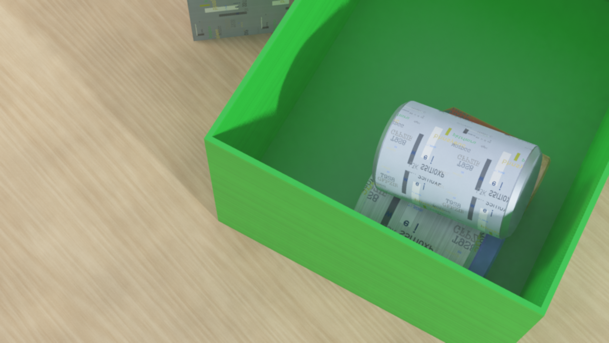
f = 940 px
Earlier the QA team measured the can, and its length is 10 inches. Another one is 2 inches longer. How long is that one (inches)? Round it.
12 inches
